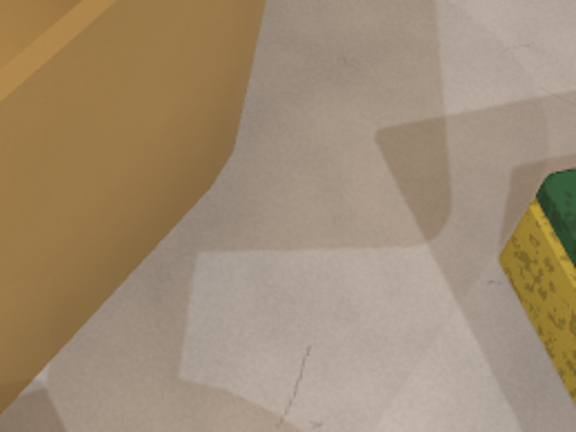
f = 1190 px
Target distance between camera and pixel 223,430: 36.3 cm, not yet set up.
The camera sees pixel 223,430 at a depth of 20 cm.
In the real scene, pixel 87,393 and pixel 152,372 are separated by 1.2 cm, point to point.
